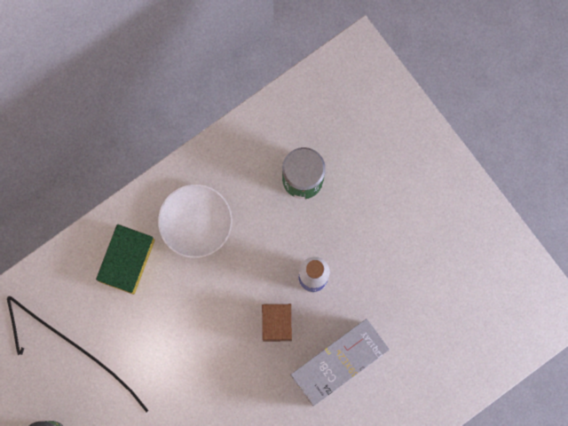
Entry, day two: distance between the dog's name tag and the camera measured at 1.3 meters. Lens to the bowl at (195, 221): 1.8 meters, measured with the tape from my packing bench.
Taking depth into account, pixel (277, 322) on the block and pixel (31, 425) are 0.34 meters apart.
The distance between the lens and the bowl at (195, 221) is 1.8 meters.
